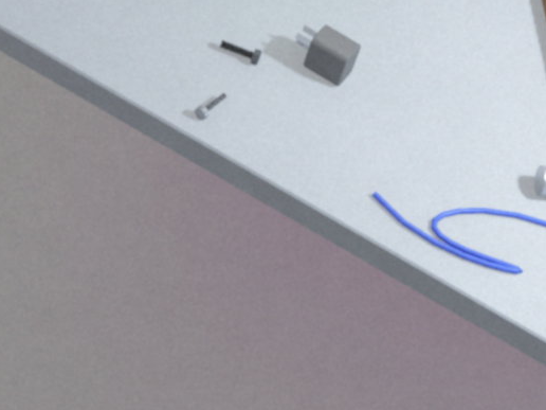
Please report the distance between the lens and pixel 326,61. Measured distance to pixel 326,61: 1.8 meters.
1.8 meters
